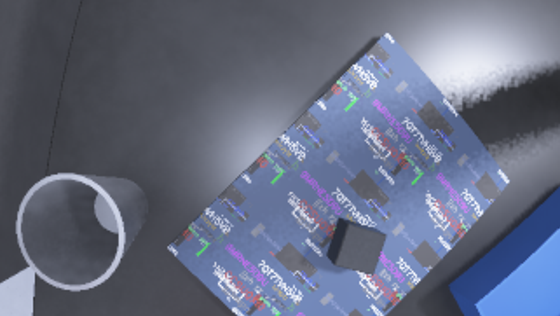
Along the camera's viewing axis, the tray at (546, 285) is 34.9 cm out.
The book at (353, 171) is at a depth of 31.8 cm.
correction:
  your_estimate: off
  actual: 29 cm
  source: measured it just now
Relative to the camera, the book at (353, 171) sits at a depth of 29 cm.
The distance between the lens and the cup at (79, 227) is 25.4 cm.
